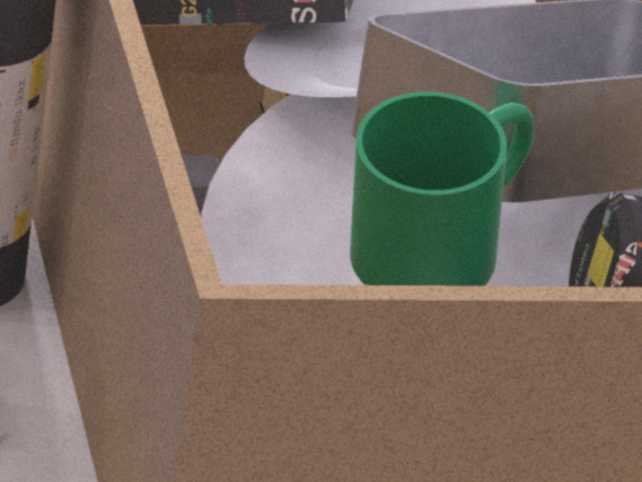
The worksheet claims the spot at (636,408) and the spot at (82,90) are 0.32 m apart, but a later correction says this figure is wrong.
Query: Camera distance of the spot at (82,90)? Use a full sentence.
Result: The spot at (82,90) has a depth from the camera of 2.09 m.
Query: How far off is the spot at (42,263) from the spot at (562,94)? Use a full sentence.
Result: The 3D distance between the spot at (562,94) and the spot at (42,263) comes to 0.36 m.
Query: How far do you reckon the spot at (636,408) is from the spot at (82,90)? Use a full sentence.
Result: A string stretched from the spot at (636,408) to the spot at (82,90) would measure 0.39 m.
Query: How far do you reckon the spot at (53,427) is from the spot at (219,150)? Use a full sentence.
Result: A string stretched from the spot at (53,427) to the spot at (219,150) would measure 0.31 m.
